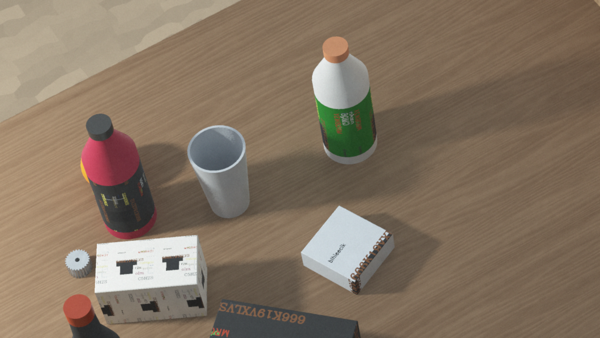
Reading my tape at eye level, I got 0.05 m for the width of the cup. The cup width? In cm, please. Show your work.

Physical size ≈ 5.0 cm (your figure)
There's nothing to calculate: the width is 5.0 cm.
